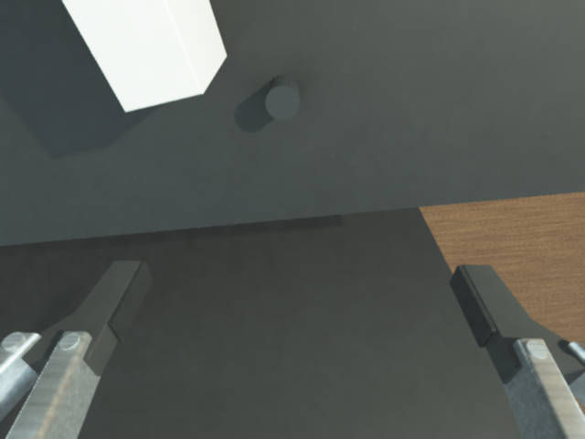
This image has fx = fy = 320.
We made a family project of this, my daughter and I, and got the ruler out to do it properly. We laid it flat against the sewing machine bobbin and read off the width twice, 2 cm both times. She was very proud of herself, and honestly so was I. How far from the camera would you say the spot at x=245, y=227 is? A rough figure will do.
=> 81 cm
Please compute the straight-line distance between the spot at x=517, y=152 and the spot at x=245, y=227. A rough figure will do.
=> 63 cm
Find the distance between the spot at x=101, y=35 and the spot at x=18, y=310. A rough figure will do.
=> 80 cm
